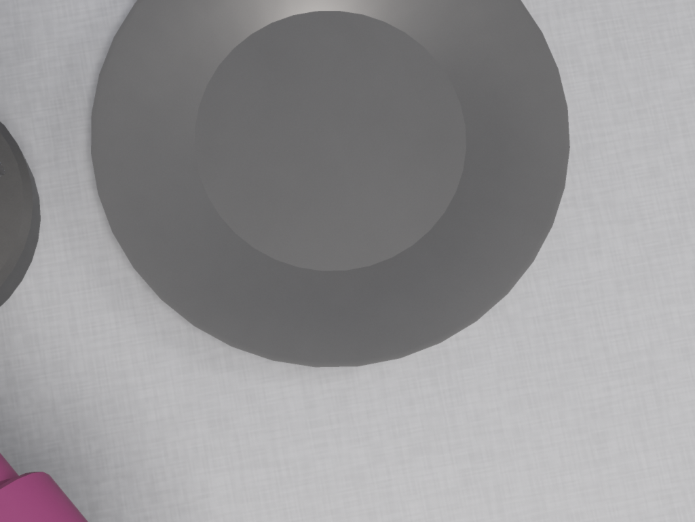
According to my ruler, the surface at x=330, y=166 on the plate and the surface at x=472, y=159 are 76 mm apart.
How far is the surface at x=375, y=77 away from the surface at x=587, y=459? 231 mm.
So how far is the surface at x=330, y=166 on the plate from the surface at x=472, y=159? 76 mm.
